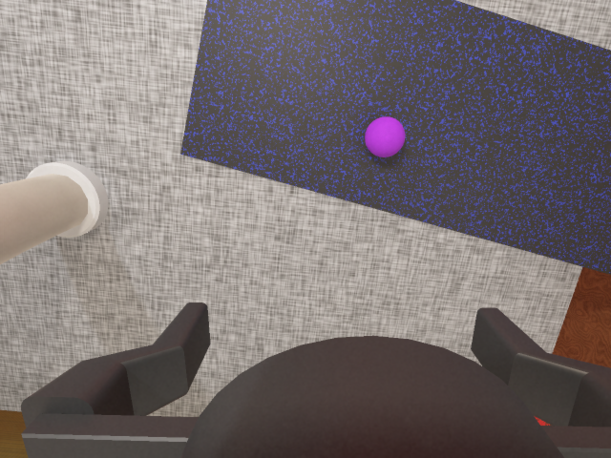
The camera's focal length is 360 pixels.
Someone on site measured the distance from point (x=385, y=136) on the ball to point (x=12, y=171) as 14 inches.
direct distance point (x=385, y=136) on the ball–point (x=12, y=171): 14 inches
